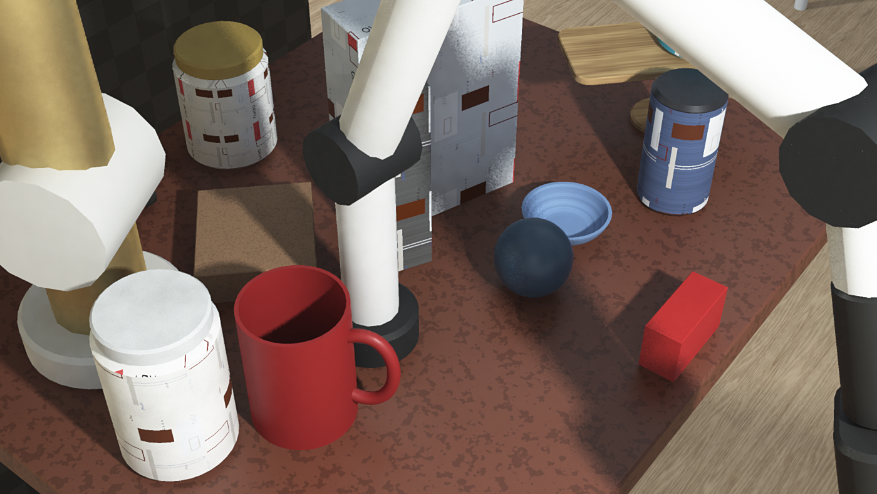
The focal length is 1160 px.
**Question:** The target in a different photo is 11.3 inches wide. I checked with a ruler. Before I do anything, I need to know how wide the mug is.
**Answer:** Approximately 5.3 inches.

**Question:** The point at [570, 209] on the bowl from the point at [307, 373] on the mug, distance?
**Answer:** Approximately 13.8 inches.

